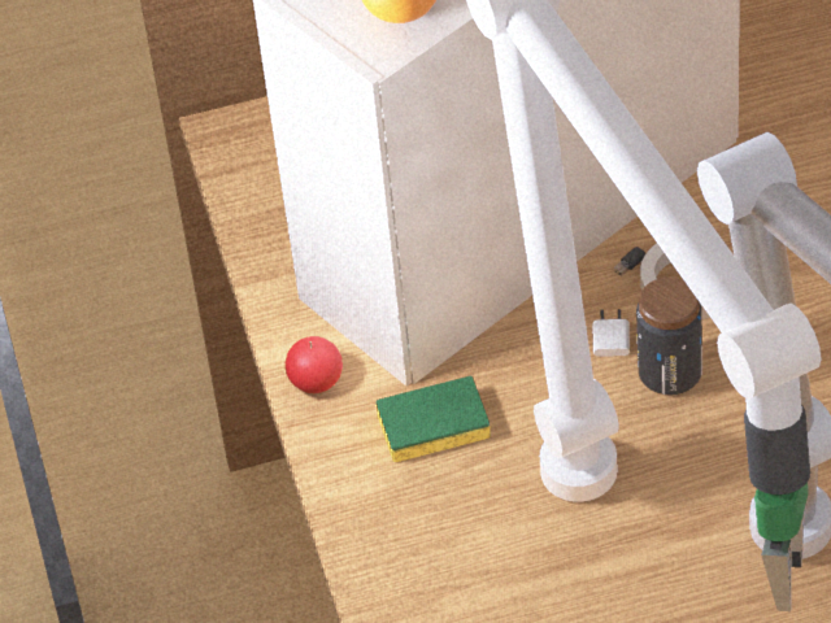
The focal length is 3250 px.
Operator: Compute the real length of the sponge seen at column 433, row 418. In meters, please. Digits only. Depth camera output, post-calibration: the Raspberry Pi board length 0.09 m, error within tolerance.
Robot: 0.11
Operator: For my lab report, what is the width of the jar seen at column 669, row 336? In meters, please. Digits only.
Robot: 0.07
